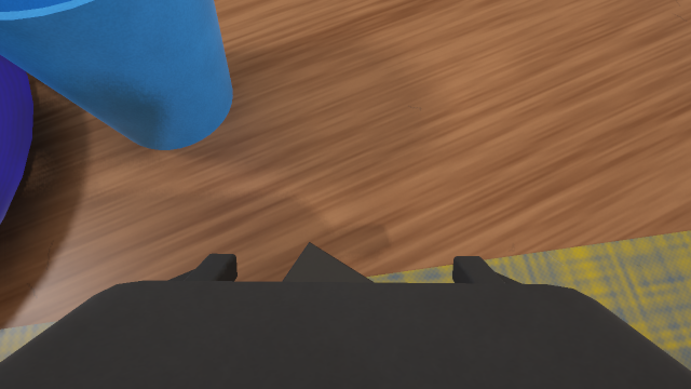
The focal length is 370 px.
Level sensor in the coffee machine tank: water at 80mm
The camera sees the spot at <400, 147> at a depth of 181mm.
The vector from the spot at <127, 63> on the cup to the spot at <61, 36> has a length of 20mm.
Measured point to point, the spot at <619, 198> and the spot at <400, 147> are 102mm apart.
